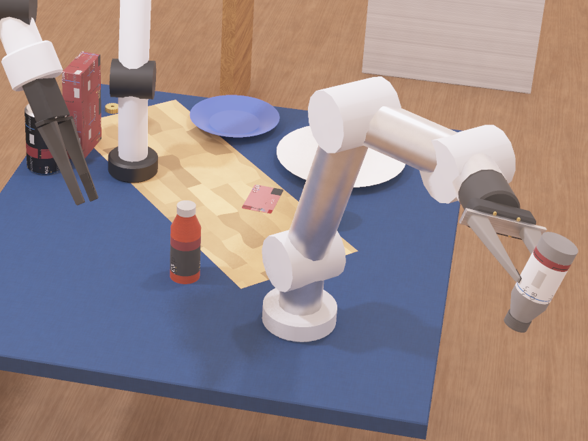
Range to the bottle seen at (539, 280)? 1.66 meters
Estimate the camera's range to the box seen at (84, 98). 2.57 meters
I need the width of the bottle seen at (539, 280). 0.04 meters
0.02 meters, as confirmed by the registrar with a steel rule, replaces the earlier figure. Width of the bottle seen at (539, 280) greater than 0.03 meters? No
